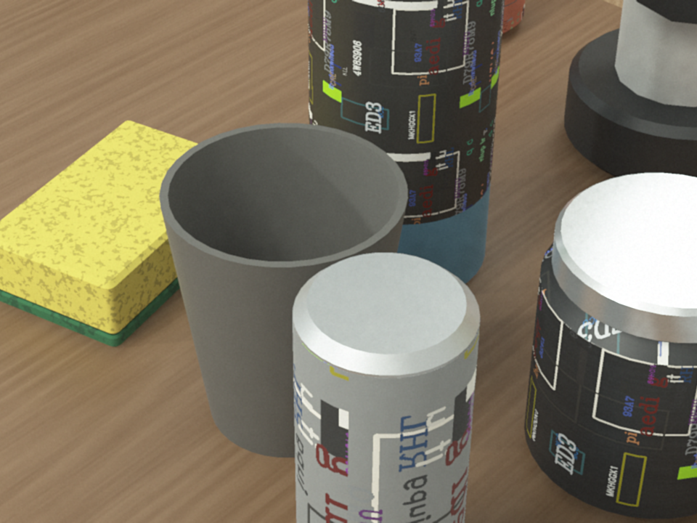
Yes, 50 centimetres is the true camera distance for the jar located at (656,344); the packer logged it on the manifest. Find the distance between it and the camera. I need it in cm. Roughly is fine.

The camera is 50 centimetres from the jar located at (656,344).

